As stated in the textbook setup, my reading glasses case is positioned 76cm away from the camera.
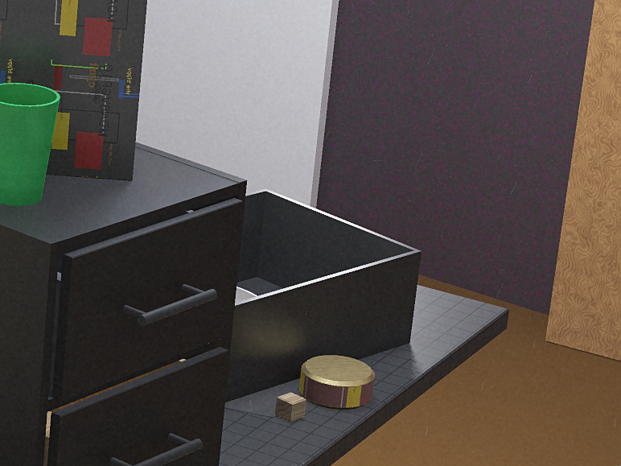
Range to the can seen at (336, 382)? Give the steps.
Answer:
Physical size ~ 8.4 cm
Opposite edges: (300, 378), (372, 386)
Apparent size = sqrt((372 - 300)**2 + (386 - 378)**2) = 72 px
Focal length ~ 2710 px
Depth = focal length * physical size / apparent size = 2710 * 8.4 / 72 = 316.2 cm
